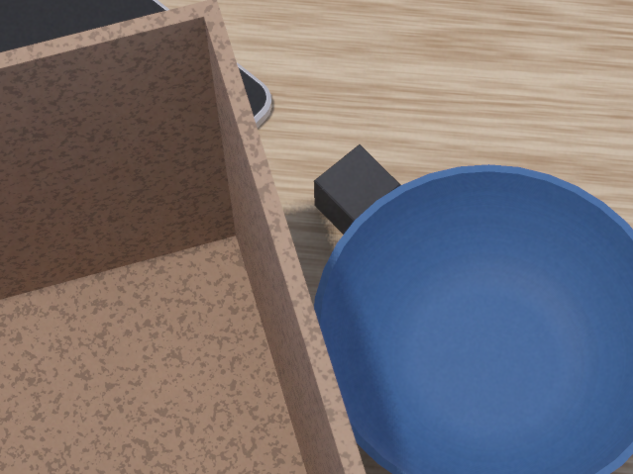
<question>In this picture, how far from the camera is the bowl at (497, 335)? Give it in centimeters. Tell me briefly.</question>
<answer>Maybe 61.6 centimetres.</answer>
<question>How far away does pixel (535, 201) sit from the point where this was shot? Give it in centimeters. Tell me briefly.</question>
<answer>61.3 centimetres or so.</answer>
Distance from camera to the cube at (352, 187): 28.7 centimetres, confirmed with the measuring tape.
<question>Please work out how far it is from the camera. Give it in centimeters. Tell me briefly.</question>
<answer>28.7 centimetres, going by the figure you gave.</answer>
